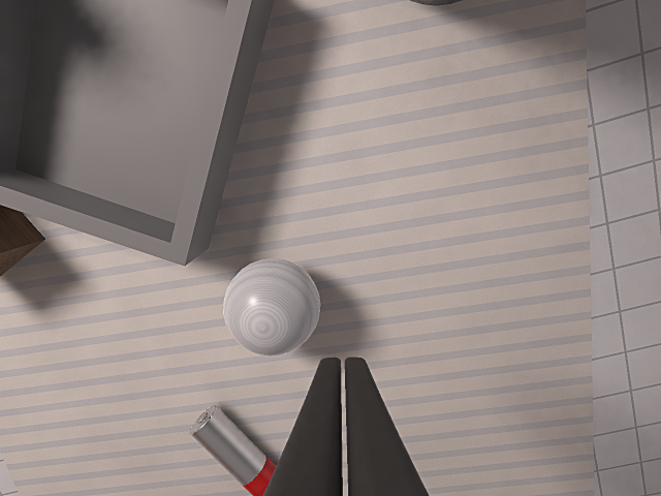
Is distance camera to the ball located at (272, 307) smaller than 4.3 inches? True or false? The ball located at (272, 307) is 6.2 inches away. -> False.
